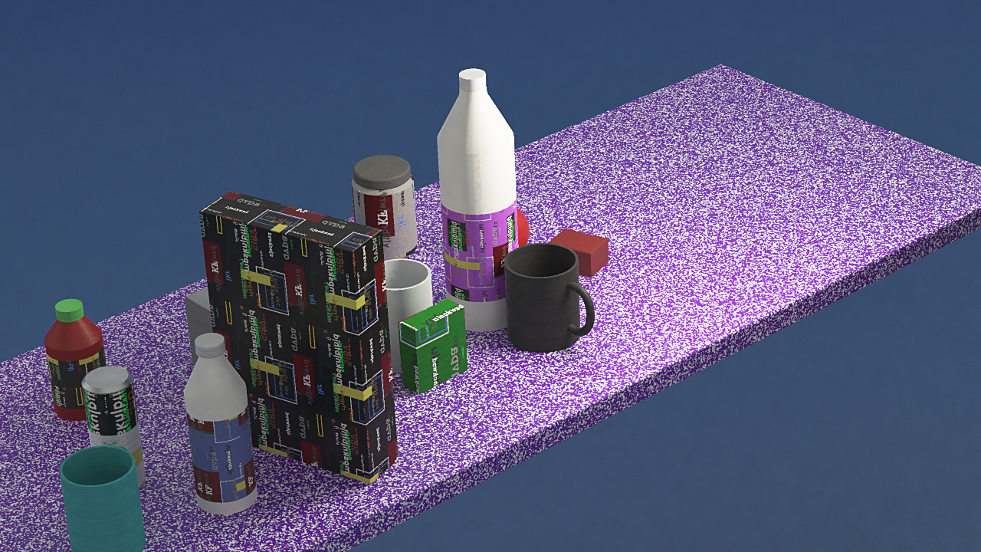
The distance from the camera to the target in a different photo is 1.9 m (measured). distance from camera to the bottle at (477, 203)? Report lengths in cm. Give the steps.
True size ≈ 8.7 cm
Edges: (440, 202), (516, 198)
Apparent size = √((516 − 440)² + (202 − 198)²) = 76 px
Focal length ≈ 2450 px
Depth = focal length × true size ÷ apparent size = 2450 × 8.7 ÷ 76 = 280.5 cm
